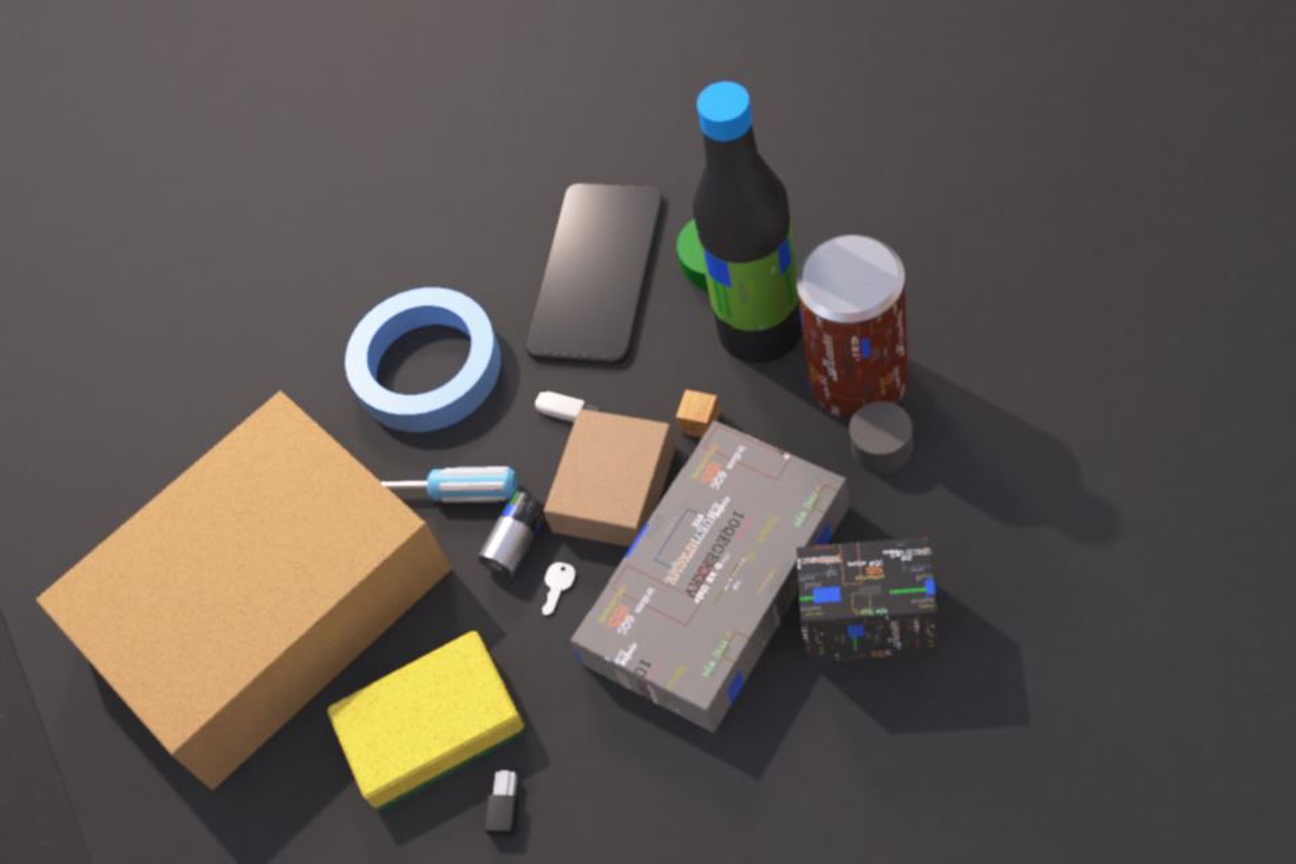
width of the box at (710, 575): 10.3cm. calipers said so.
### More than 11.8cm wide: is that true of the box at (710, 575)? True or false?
false

